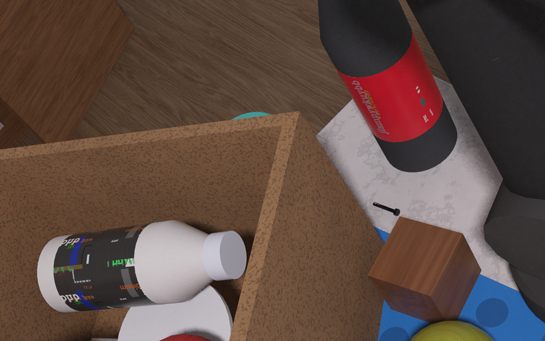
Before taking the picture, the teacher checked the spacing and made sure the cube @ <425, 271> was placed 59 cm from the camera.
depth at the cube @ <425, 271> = 59 cm
